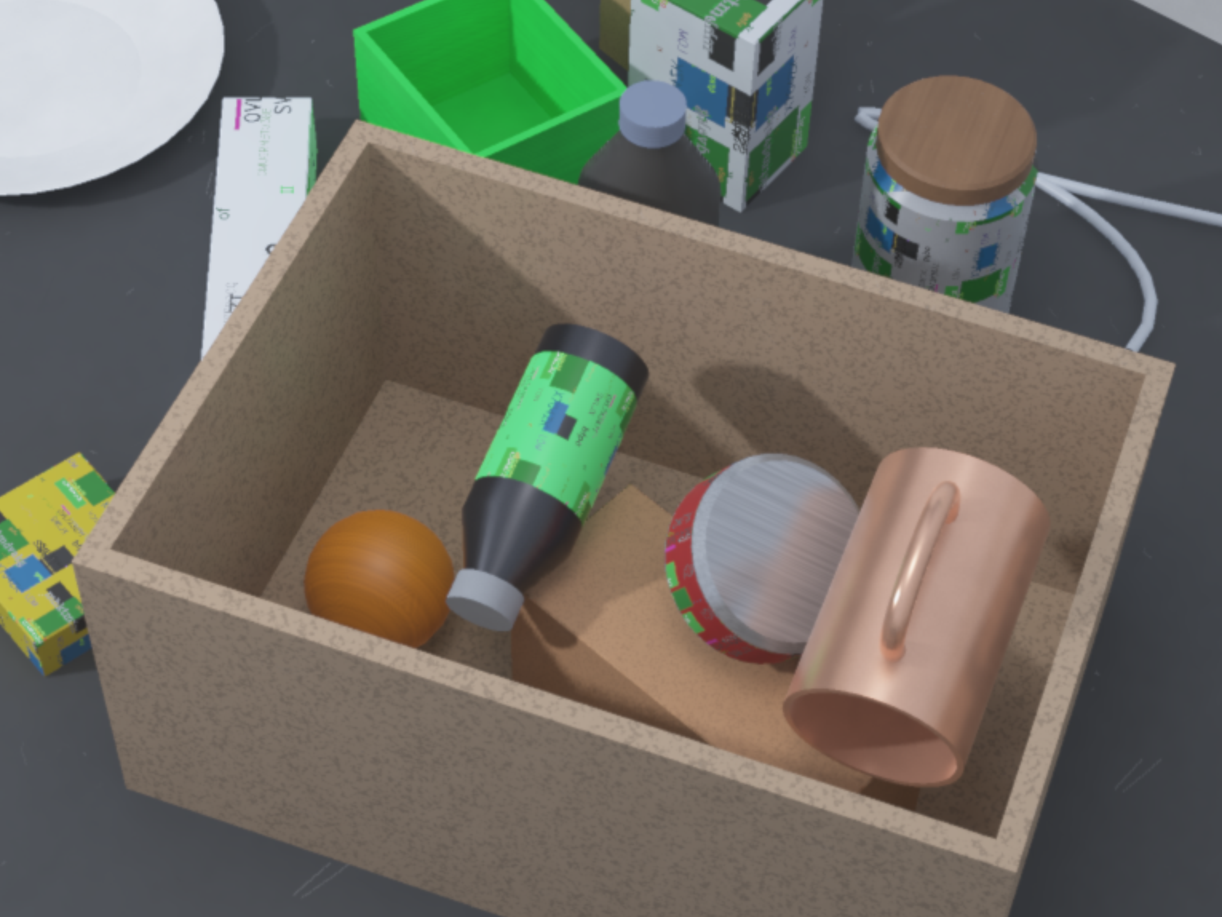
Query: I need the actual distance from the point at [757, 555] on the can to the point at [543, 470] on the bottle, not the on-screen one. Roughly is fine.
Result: 10 centimetres
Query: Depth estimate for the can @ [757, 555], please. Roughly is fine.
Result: 107 centimetres
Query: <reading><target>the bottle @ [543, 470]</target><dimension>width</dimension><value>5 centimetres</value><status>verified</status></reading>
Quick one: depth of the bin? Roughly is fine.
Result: 144 centimetres
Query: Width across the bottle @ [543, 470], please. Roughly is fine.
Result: 5 centimetres
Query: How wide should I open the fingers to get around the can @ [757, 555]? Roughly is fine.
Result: 7 centimetres
